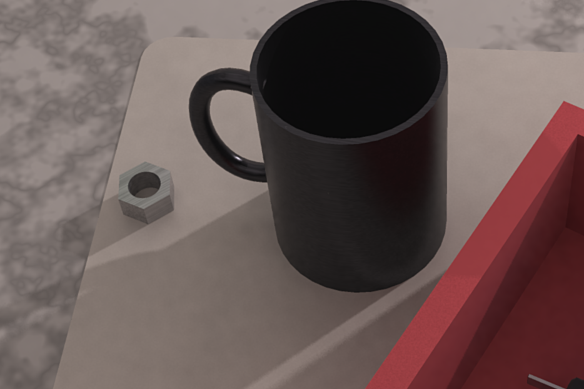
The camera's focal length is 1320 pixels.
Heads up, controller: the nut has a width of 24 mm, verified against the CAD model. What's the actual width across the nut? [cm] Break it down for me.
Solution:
Physical size ≈ 2.4 cm (your figure)
Answer: 2.4 cm
